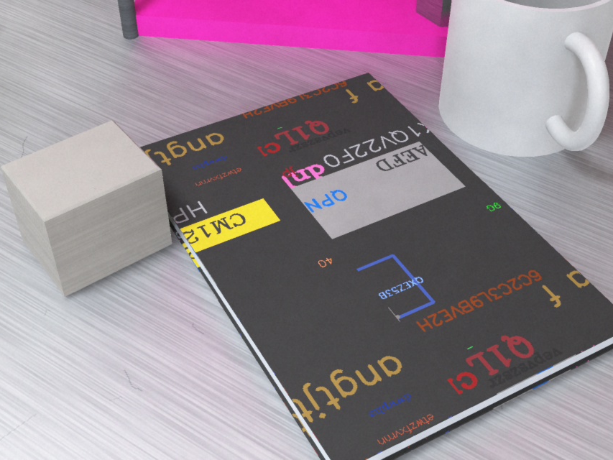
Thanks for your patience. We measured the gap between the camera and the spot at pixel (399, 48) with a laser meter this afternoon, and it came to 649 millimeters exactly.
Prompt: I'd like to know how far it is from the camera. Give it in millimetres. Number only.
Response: 649

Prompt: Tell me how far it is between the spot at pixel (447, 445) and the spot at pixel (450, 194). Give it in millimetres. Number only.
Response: 160

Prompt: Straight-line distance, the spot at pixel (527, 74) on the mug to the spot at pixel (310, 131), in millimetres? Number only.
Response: 135

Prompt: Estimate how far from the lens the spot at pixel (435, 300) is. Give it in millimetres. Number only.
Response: 467

